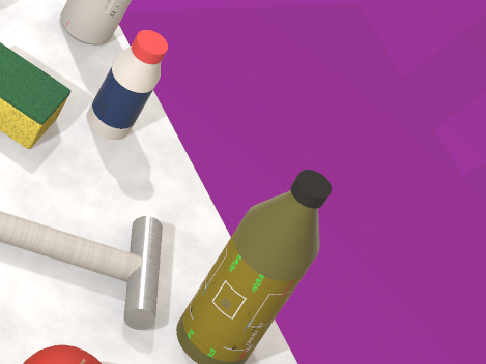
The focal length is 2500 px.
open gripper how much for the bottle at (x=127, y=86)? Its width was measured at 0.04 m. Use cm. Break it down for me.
Actual span = 4.0 cm (from the question)
No estimate is needed, so the answer is 4.0 cm.
